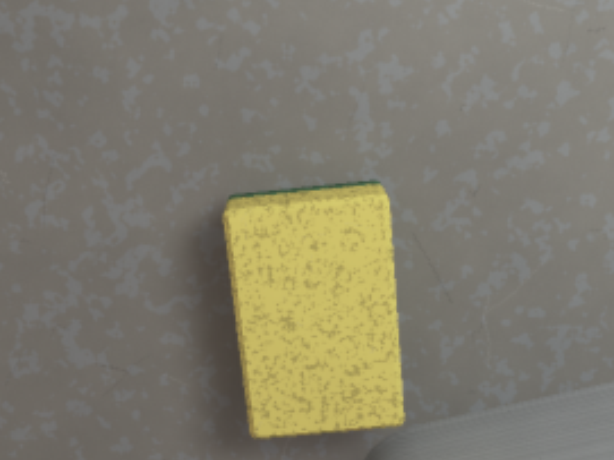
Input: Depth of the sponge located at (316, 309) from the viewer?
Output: 308 millimetres
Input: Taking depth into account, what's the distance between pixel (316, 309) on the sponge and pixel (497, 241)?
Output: 74 millimetres
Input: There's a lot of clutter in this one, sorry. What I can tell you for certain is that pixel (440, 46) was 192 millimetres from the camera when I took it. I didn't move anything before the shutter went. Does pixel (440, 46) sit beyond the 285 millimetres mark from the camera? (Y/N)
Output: N
